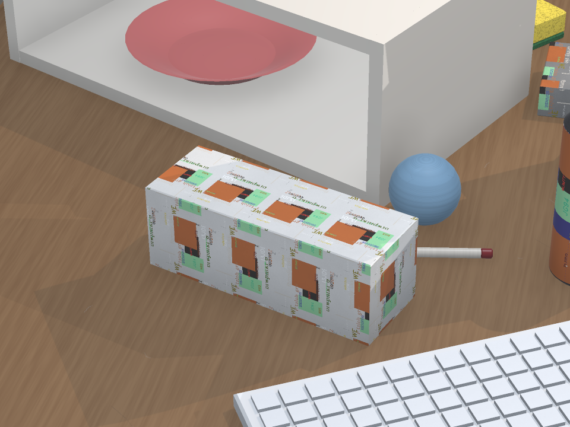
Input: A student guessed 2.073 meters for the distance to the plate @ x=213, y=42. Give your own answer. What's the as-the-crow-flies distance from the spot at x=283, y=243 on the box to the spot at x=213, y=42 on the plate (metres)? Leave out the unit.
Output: 0.4
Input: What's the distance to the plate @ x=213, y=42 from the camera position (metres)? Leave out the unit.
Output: 1.49
